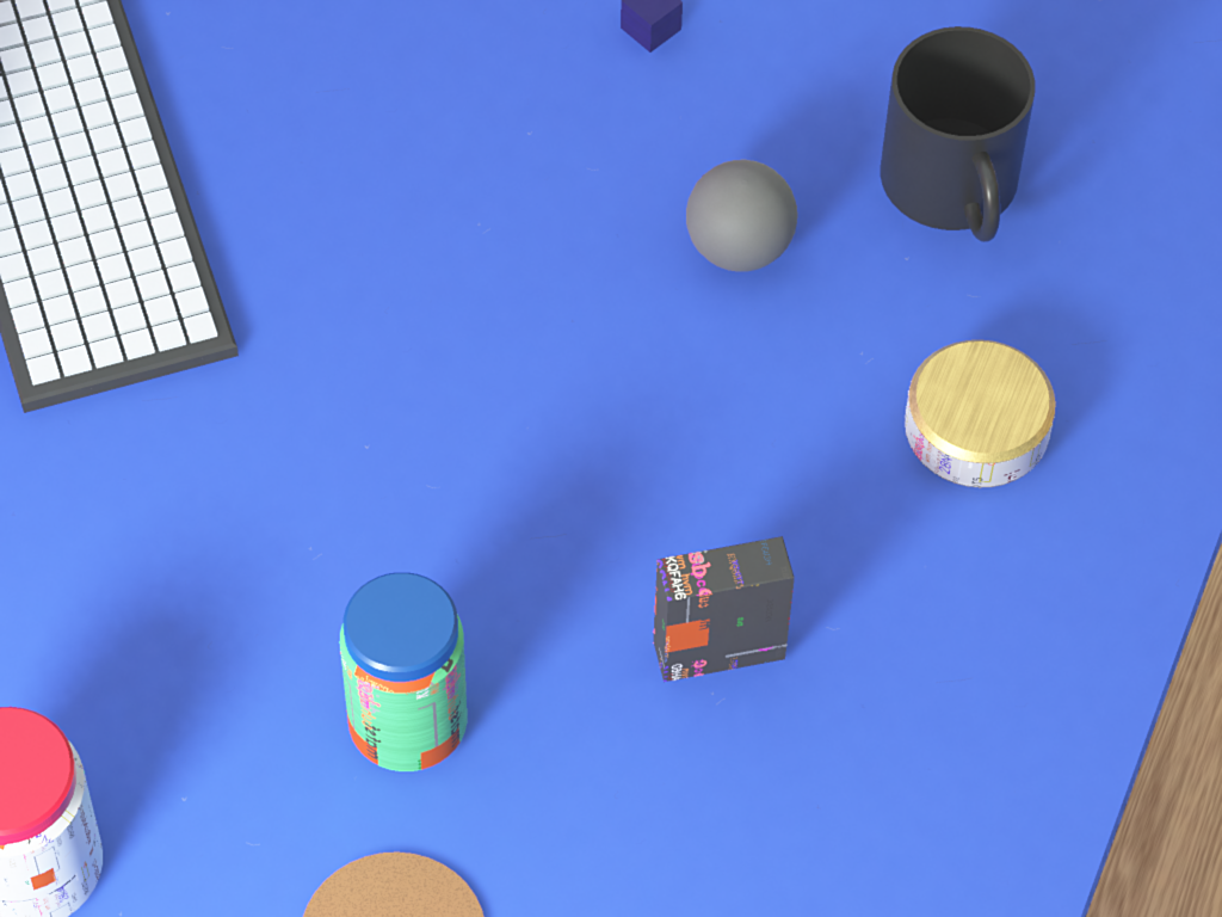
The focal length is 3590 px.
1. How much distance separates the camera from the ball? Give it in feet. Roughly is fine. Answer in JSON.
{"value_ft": 7}
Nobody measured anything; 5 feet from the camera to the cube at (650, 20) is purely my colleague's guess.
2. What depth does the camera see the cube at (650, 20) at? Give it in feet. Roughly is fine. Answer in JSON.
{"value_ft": 7}
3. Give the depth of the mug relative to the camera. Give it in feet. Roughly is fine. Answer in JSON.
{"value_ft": 7}
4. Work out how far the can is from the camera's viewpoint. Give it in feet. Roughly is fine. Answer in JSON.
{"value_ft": 7}
